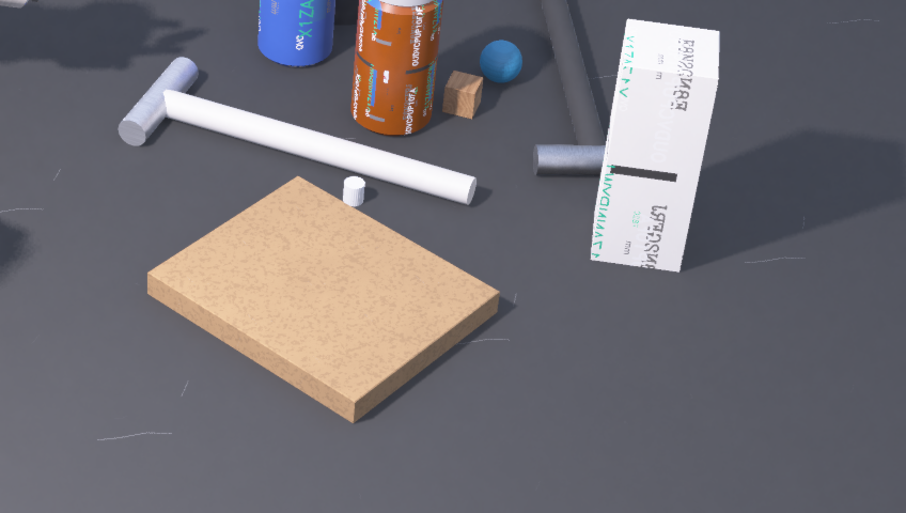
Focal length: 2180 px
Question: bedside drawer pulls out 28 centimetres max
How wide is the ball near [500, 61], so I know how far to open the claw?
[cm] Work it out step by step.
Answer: Distance ≈ 202.8 cm
Opposite edges: (486, 76), (515, 46)
Size in the image = √((515 − 486)² + (76 − 46)²) = 42 px
True size = distance × size in the image ÷ focal length = 202.8 × 42 ÷ 2180 = 3.9 cm
